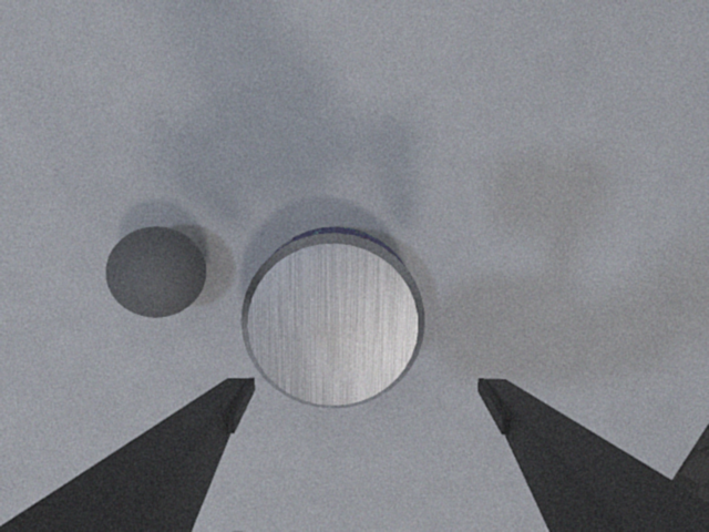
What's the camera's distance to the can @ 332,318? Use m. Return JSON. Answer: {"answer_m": 0.189}
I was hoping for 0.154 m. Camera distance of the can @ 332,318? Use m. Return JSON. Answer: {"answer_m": 0.189}
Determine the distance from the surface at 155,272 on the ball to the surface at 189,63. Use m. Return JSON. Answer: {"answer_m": 0.101}
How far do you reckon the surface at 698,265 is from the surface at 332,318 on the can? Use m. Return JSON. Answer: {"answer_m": 0.197}
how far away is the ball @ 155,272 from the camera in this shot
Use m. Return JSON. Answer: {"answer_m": 0.178}
